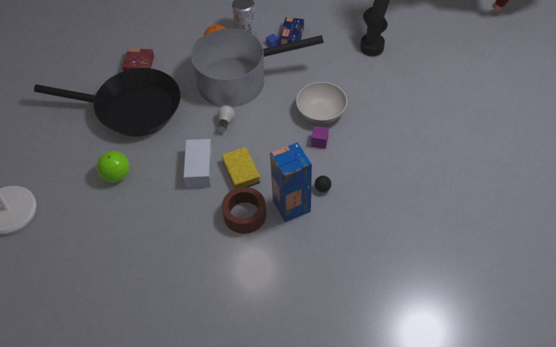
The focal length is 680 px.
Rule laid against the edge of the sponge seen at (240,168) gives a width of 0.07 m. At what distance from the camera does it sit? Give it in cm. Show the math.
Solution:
Physical span ≈ 7.0 cm (your figure)
Endpoints: (228, 174), (253, 163)
Span in the image = sqrt((253 - 228)^2 + (174 - 163)^2) = 27 px
Depth = focal length * physical span / span in the image = 680 * 7.0 / 27 = 176.3 cm
